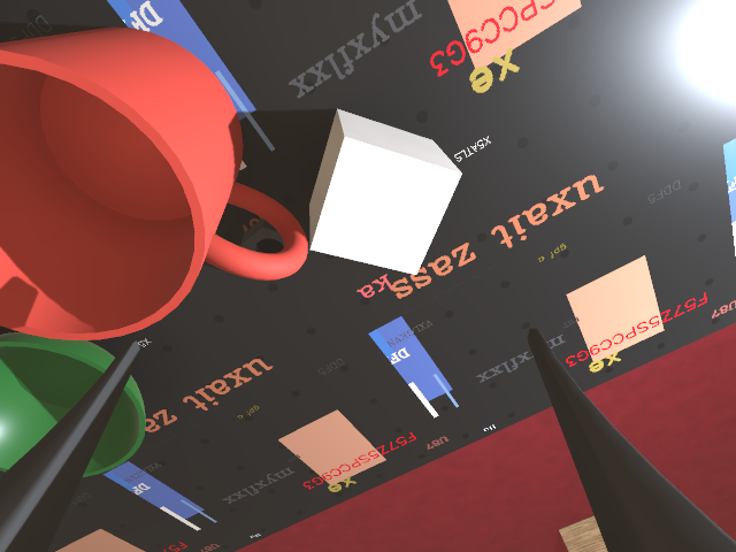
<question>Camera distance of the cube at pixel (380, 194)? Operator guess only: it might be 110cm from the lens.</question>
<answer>Close to 17.9cm.</answer>
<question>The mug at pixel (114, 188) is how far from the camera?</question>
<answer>It's roughly 21cm from the lens.</answer>
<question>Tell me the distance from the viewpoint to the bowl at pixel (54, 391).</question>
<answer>It's 27.1cm away.</answer>
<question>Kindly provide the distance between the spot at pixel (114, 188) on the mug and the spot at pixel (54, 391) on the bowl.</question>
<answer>Looks like 14.5cm.</answer>
